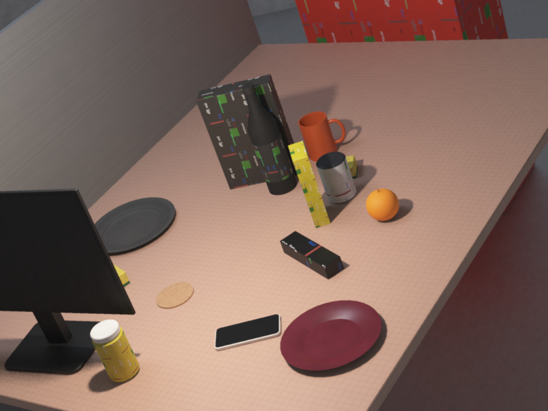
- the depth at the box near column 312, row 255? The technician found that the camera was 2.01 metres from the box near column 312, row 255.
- 2.01 metres.
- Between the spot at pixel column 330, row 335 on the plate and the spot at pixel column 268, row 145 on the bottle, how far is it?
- Roughly 0.5 metres.
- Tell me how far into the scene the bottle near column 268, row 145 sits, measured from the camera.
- Roughly 2.21 metres.
